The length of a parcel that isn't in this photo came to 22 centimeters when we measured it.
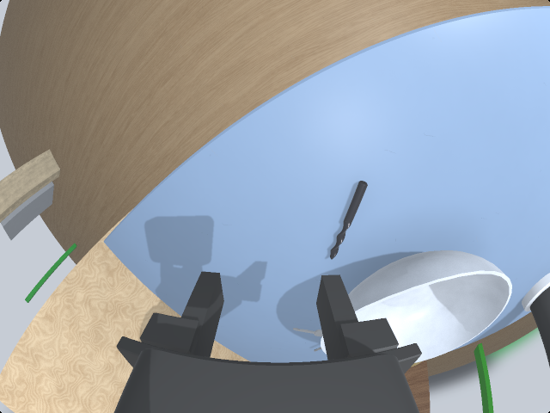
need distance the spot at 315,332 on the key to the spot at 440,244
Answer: 21.1 centimeters
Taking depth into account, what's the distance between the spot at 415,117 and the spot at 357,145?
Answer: 4.5 centimeters
